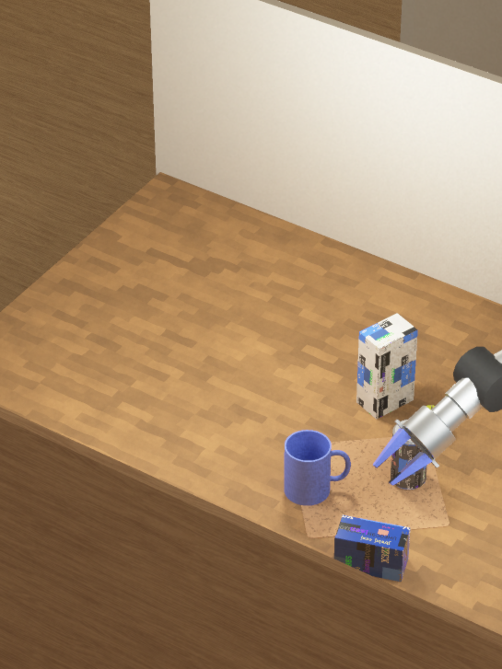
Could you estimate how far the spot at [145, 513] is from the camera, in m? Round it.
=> approx. 3.5 m
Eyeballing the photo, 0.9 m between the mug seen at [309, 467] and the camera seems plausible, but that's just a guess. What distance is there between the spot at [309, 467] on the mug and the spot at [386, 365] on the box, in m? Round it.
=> approx. 0.3 m
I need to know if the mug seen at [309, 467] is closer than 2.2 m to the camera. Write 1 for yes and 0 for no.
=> 0
